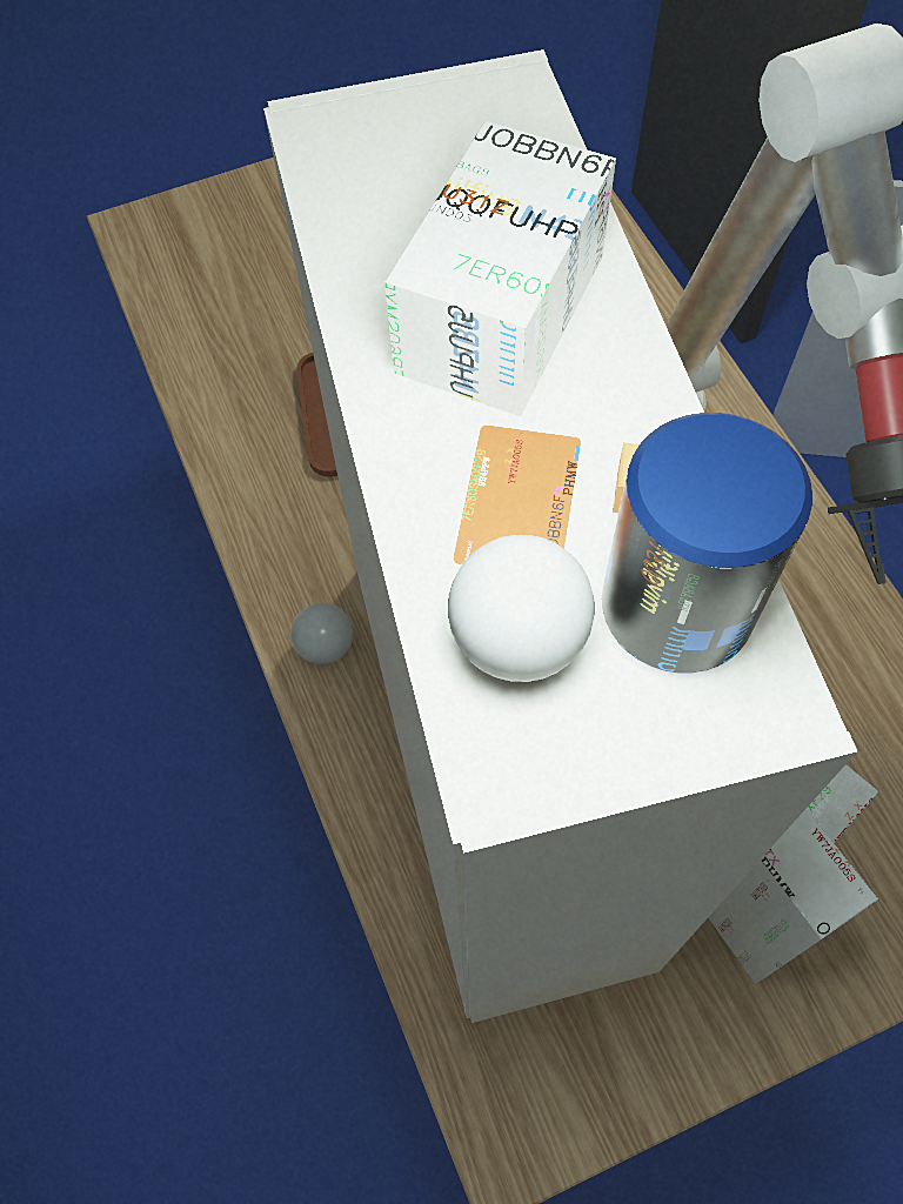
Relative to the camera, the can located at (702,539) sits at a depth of 16.8 inches.
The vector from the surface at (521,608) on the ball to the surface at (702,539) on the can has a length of 3.3 inches.
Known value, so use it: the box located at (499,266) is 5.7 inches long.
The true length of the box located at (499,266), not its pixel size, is 5.7 inches.
